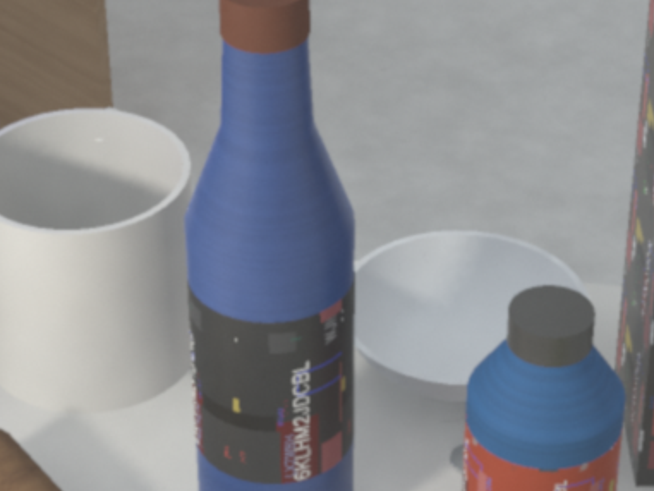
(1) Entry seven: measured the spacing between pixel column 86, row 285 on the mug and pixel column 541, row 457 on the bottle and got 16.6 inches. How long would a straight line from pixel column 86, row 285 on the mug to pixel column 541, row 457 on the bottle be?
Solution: 16.6 inches.
